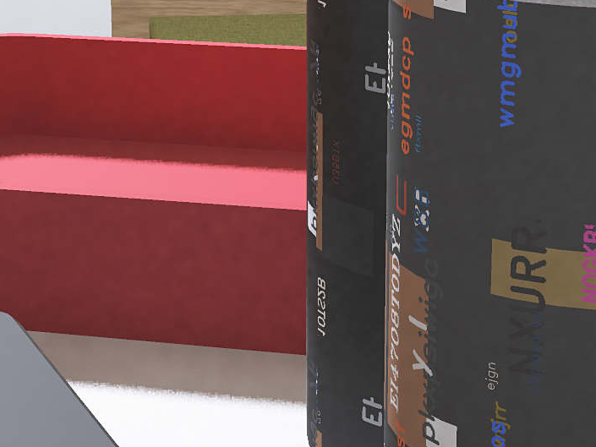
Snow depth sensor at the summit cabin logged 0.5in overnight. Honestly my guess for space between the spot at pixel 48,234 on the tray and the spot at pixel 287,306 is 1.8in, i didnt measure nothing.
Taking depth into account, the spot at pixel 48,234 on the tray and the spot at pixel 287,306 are 2.3in apart.
